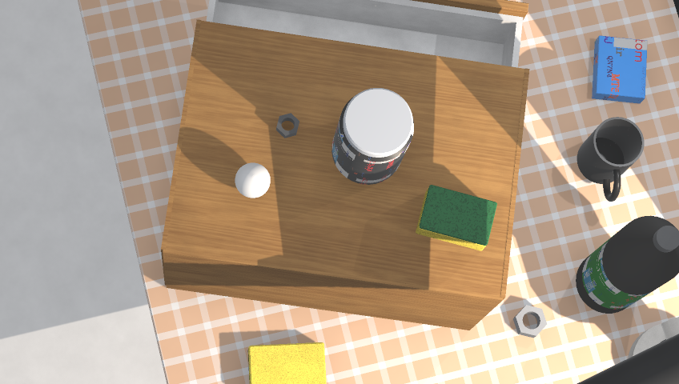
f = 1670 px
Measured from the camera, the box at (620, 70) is 7.7 feet away.
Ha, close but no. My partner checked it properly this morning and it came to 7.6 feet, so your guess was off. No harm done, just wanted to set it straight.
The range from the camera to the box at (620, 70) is 7.6 feet.
